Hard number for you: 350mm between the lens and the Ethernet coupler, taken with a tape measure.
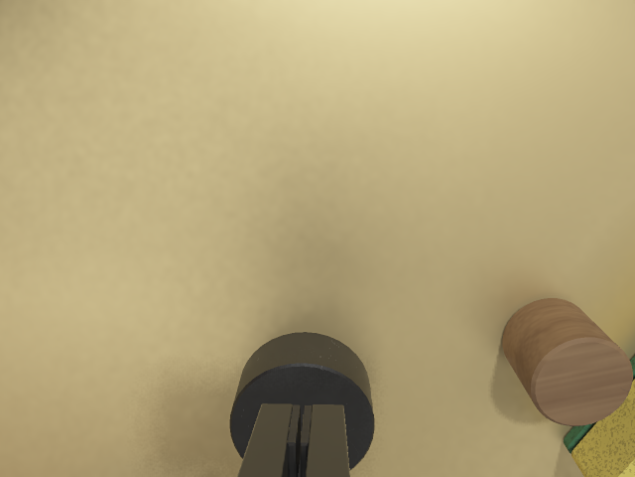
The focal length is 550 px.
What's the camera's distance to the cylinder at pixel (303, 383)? ~168mm
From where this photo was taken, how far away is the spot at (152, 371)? ~193mm
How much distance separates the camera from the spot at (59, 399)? ~197mm
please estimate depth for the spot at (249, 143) ~168mm
